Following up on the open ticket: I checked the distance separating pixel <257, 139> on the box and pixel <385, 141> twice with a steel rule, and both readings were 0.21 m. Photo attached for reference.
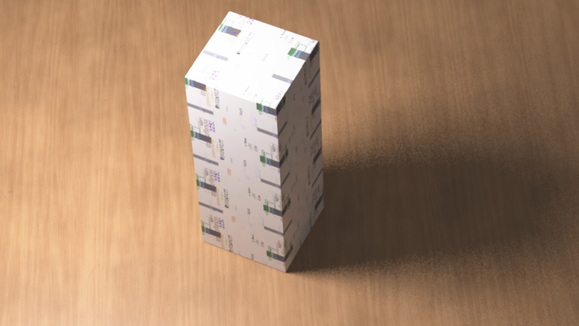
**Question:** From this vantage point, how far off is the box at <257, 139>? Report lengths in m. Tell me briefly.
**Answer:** The depth at the box at <257, 139> is 1.25 m.

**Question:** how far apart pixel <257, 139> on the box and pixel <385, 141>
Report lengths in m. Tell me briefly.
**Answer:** Pixel <257, 139> on the box and pixel <385, 141> are 0.21 m apart.

